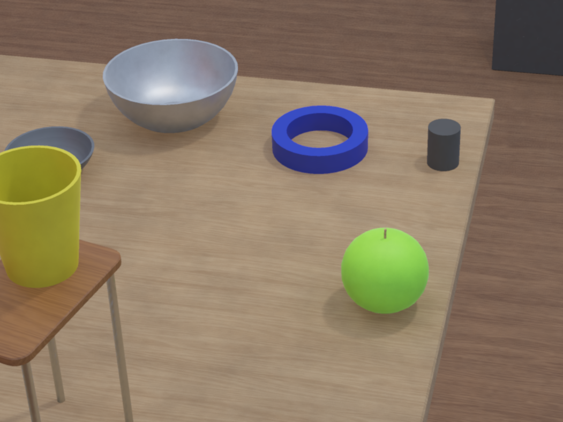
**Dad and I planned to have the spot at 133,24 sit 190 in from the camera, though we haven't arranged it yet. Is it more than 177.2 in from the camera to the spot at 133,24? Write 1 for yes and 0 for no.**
0

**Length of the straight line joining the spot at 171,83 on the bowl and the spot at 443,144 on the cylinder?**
about 14.4 in

